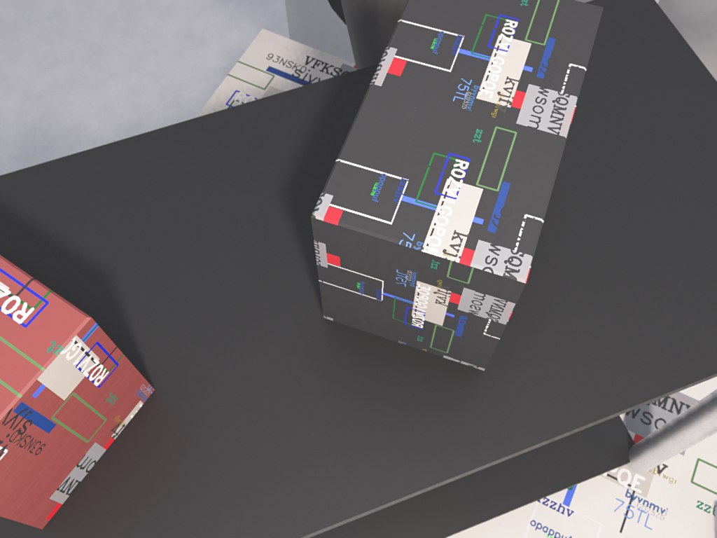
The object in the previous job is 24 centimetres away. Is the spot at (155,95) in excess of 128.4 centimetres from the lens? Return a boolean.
true

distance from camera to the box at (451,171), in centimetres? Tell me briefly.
The depth is 22.5 centimetres.

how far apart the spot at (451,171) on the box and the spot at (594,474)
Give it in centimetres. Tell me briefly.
Just about 39.7 centimetres.

